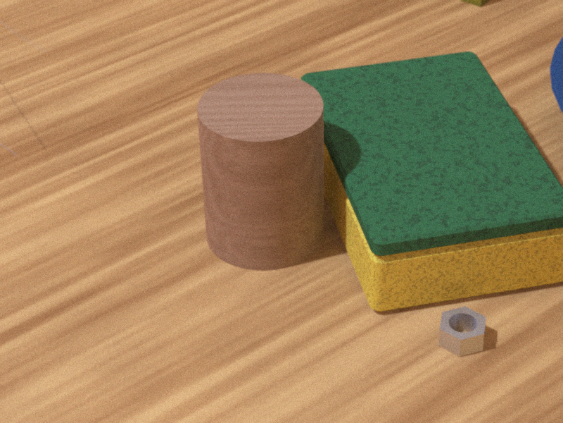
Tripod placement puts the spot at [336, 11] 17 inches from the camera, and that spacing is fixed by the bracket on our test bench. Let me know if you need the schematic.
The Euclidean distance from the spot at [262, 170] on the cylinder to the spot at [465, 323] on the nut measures 2.3 inches.
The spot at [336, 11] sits 17 inches from the camera.
